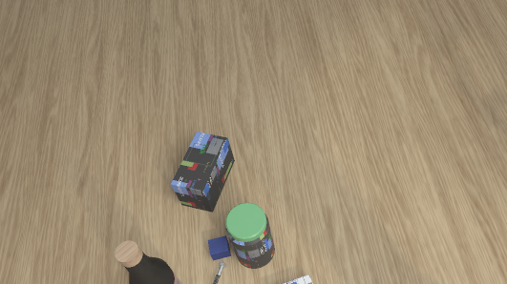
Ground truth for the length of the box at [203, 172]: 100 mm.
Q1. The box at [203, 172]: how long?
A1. 100 mm

